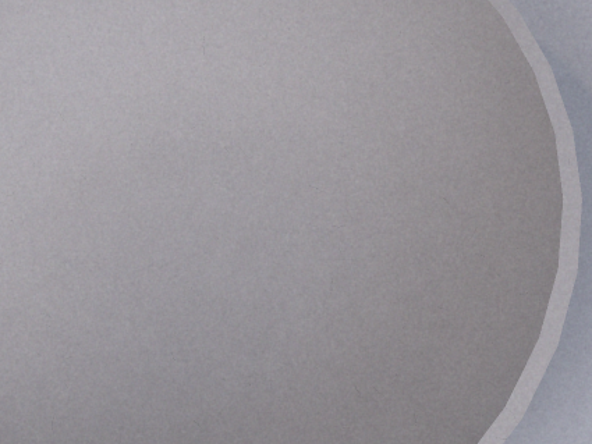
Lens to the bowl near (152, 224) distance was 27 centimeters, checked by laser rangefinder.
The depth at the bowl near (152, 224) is 27 centimeters.
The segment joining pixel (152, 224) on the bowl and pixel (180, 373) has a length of 3.6 centimeters.
